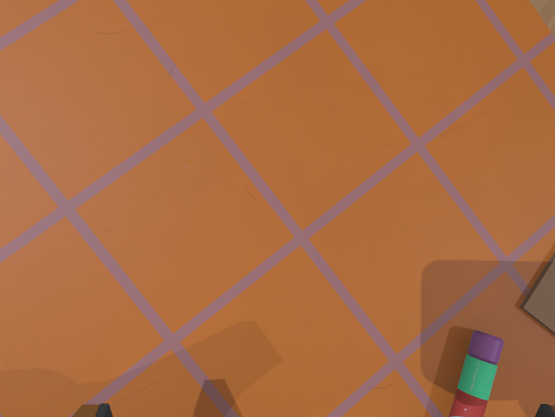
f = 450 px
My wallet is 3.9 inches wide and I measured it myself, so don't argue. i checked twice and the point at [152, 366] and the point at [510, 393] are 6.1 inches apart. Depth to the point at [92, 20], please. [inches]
Seen from the camera, the point at [92, 20] lies at a depth of 7.2 inches.

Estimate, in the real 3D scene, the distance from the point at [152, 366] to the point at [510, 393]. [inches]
Taking depth into account, the point at [152, 366] and the point at [510, 393] are 6.1 inches apart.

